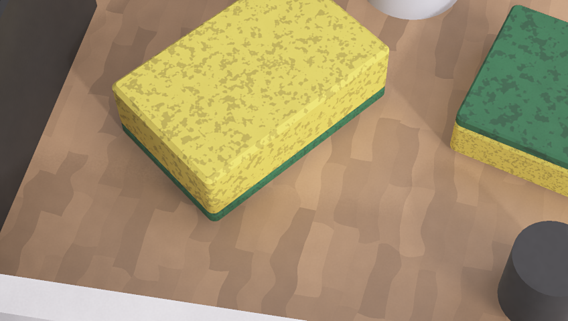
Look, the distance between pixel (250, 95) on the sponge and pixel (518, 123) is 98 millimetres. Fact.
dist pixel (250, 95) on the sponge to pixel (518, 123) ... 98 millimetres
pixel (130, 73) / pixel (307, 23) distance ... 69 millimetres
